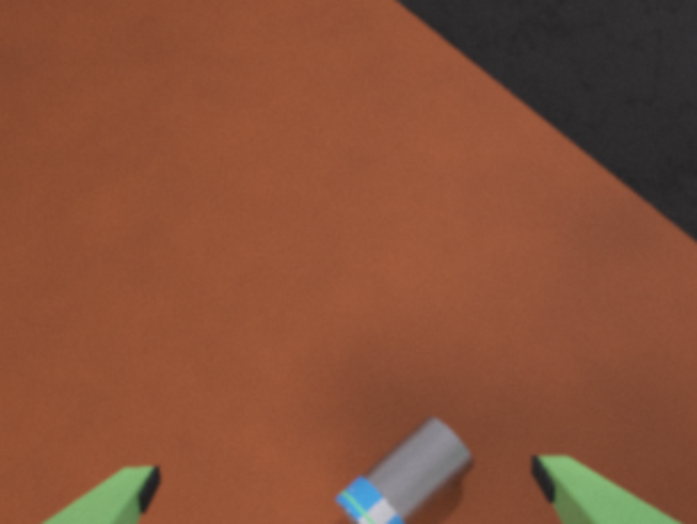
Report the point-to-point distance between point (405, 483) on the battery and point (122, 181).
It comes to 293mm.

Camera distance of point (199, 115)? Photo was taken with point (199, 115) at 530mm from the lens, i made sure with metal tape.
The answer is 530mm.

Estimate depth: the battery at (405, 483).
325mm from the camera.

